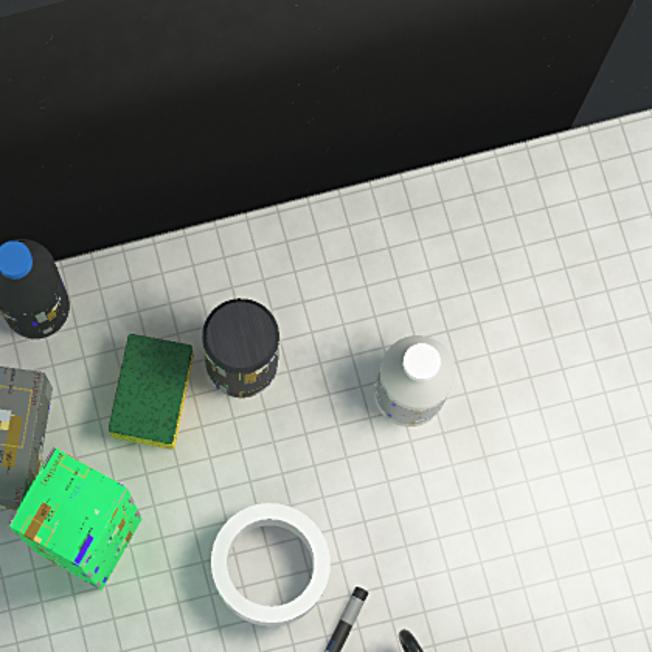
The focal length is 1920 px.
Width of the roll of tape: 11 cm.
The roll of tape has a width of 11 cm.
